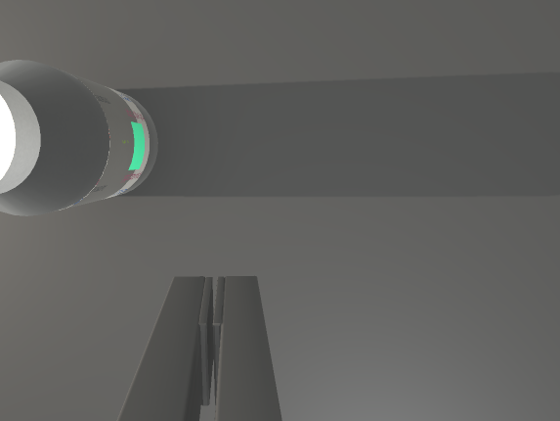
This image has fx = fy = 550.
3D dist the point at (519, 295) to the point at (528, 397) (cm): 4.5
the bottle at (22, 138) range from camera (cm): 12.6
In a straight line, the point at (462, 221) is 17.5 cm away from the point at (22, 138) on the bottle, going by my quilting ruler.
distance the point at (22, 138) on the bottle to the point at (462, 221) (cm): 17.5
